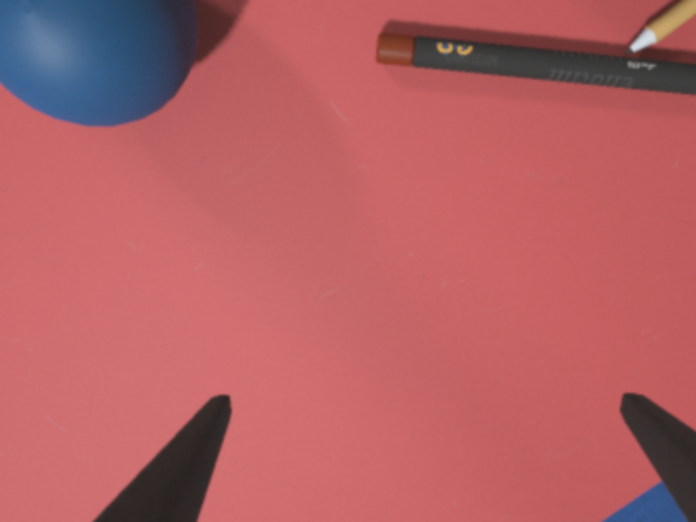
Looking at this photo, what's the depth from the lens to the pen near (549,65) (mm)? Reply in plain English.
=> The pen near (549,65) sits about 195 mm away.
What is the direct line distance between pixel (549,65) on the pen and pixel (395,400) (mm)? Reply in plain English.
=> Roughly 159 mm in a straight line.
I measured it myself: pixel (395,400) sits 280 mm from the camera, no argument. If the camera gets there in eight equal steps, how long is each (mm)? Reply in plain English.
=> That comes to 35 mm.
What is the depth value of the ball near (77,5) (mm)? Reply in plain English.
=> 156 mm from the camera.
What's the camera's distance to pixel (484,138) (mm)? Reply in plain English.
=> The depth is 233 mm.
